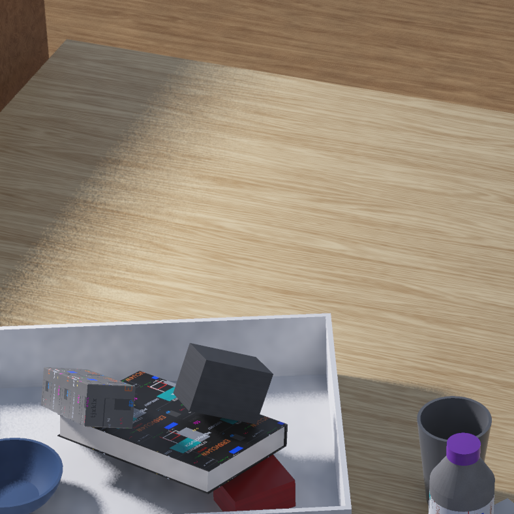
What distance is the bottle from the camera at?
1.97 m.

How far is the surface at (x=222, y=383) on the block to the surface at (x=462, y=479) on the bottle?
0.26 m.

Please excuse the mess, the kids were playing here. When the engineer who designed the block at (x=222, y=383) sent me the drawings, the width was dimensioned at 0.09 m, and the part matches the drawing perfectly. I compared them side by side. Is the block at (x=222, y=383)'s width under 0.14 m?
Yes.

